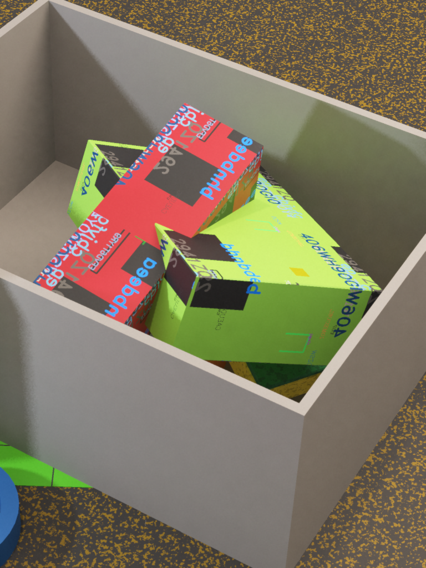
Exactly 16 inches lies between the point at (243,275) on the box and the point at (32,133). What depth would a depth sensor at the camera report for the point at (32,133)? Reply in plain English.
Relative to the camera, the point at (32,133) sits at a depth of 54.9 inches.
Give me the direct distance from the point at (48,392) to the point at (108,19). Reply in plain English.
Between the point at (48,392) and the point at (108,19), the distance is 15.2 inches.
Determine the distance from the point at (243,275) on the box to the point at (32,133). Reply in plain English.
From the point at (243,275) on the box to the point at (32,133) it is 16 inches.
